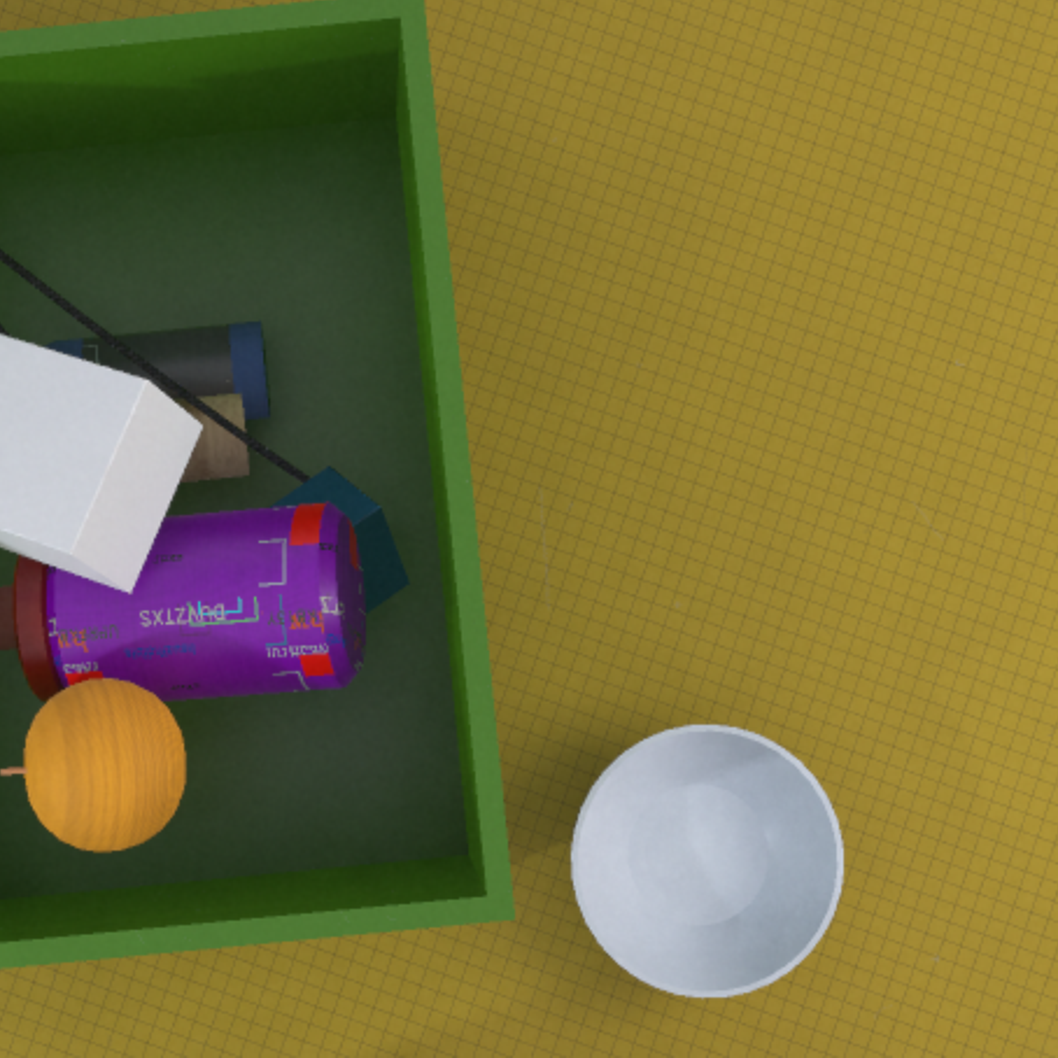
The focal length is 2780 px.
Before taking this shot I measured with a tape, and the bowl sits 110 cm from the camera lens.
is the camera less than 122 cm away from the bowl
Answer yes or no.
Yes.
